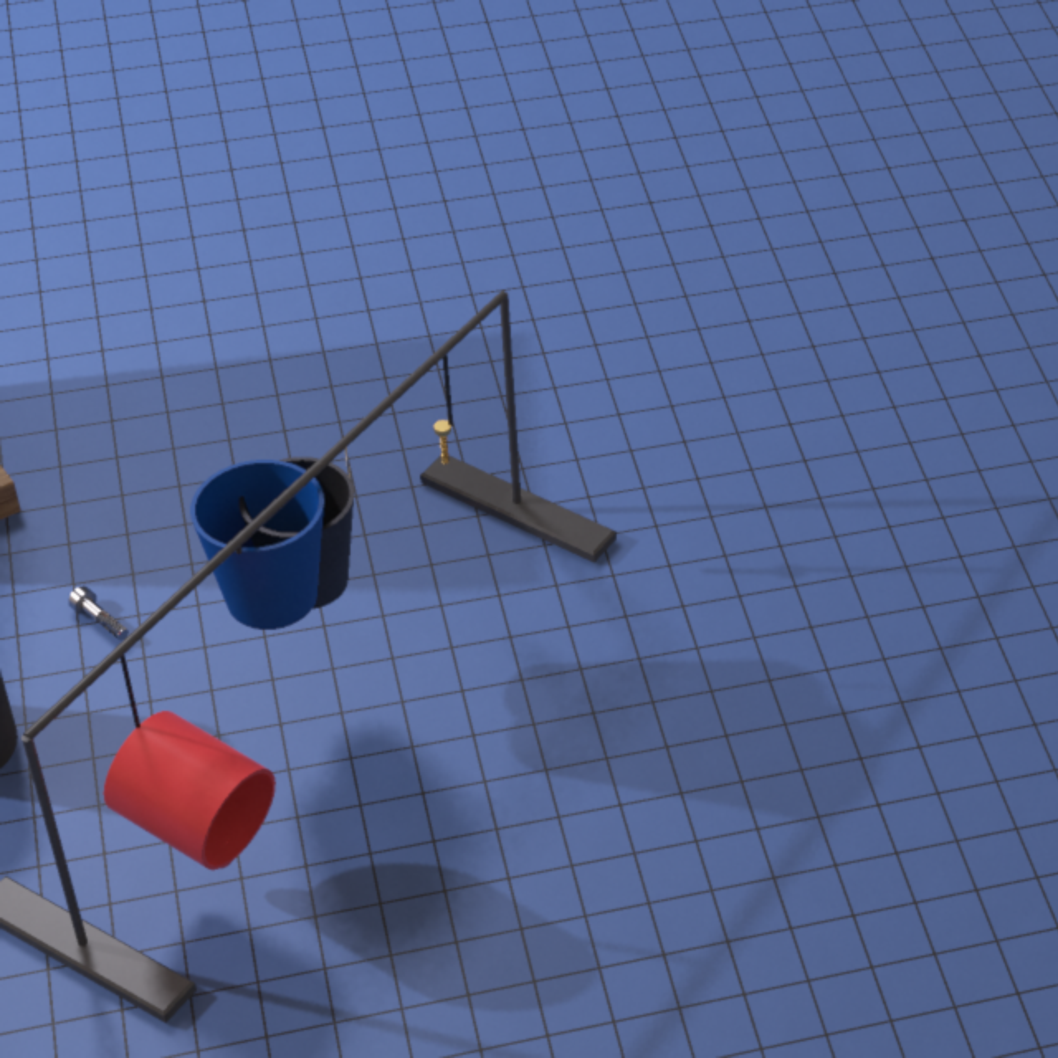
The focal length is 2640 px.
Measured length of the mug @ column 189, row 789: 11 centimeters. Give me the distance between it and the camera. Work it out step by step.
True size ≈ 11.0 cm (from the question)
Edges: (121, 749), (257, 830)
Size in pixels = √((257 − 121)² + (830 − 749)²) = 158 px
Distance = focal length × true size / size in pixels = 2640 × 11.0 / 158 = 183.8 cm
